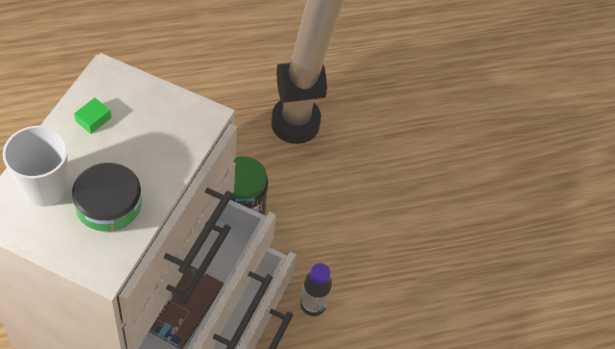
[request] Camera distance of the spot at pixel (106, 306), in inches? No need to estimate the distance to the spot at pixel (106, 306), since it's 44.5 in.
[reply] Using the given value, 44.5 in.
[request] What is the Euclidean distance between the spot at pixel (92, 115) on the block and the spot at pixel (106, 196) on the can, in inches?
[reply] I get 5.5 in.
